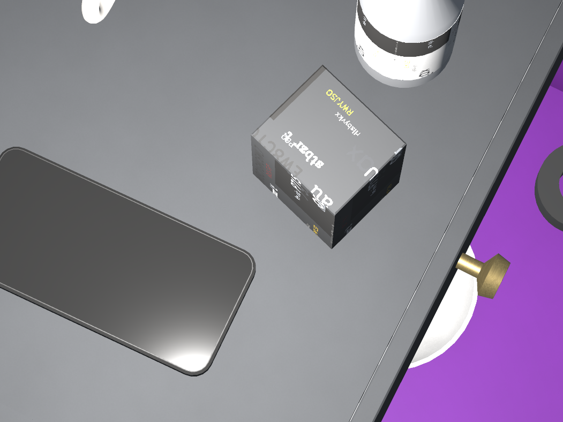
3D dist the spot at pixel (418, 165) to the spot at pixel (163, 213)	0.5ft.
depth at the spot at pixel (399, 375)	4.3ft.
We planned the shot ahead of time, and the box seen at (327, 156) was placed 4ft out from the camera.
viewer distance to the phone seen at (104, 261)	4.2ft.
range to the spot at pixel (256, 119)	4.3ft.
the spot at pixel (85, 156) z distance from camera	4.3ft.
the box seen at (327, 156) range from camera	4ft.
